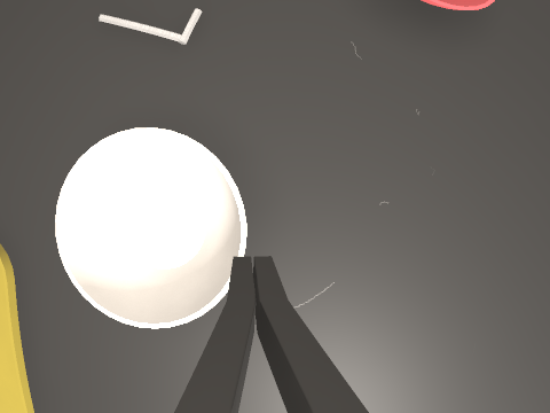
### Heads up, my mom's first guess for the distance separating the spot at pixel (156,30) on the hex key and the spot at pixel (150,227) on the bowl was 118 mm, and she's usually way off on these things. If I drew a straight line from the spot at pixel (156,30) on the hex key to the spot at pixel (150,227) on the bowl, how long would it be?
133 mm

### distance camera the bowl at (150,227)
203 mm

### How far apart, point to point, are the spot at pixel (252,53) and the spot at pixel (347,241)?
138 mm

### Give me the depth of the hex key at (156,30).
196 mm

